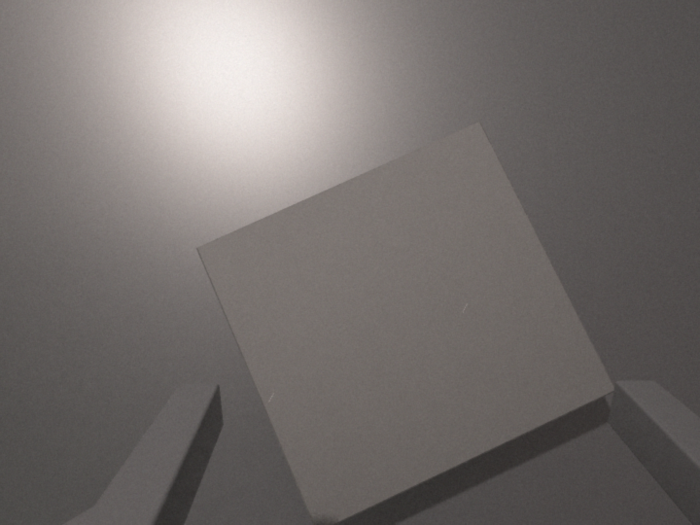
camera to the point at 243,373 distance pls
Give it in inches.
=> About 8.3 inches.
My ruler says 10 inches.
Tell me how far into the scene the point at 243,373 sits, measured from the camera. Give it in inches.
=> It's 10 inches away.
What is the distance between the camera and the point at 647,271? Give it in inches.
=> That's 10.2 inches.
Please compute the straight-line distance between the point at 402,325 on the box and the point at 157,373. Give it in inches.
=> I get 5.3 inches.
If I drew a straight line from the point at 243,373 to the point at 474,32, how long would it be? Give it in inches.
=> I get 9.2 inches.
